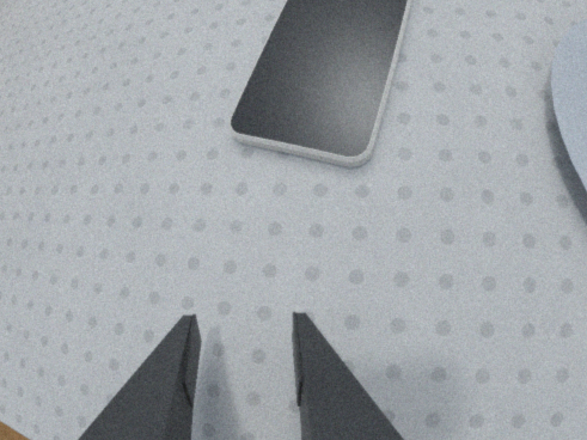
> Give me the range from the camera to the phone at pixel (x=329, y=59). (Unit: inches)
7.4 inches
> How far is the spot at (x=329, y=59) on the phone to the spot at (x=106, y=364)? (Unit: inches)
7.8 inches
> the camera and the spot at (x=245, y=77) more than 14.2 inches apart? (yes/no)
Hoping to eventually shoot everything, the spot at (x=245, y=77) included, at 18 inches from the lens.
No
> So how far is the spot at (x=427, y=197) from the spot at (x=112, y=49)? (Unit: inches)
9.5 inches
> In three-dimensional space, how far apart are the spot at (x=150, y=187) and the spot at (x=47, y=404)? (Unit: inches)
5.7 inches
